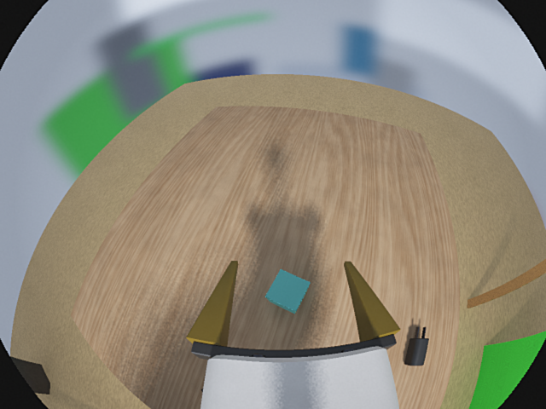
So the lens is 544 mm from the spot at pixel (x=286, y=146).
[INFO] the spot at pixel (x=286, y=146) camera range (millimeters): 544
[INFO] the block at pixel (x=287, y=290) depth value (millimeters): 249
